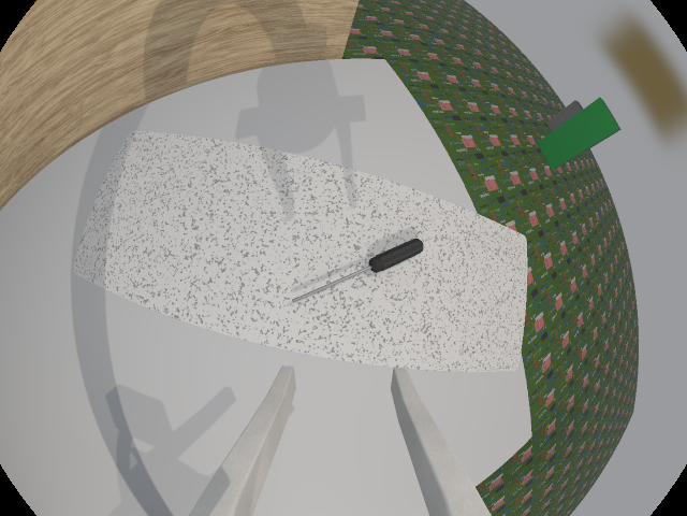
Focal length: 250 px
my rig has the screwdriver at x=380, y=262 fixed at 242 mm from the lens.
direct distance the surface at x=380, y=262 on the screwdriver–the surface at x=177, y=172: 250 mm
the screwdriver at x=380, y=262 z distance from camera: 242 mm
